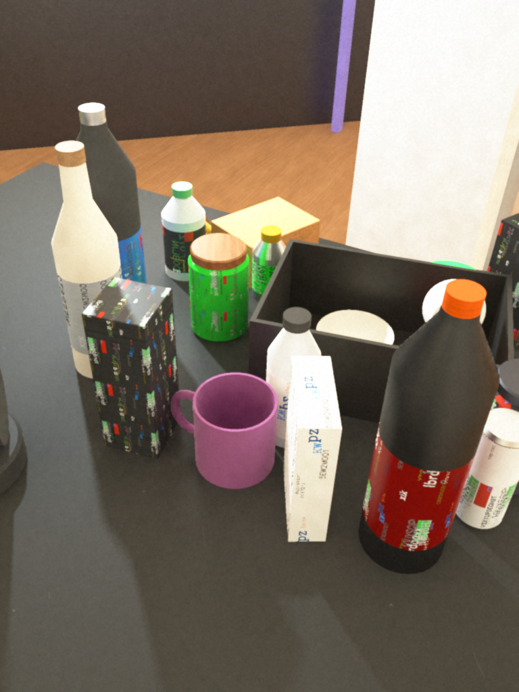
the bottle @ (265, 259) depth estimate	38.2 in.
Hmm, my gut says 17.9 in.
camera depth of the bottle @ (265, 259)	38.2 in.
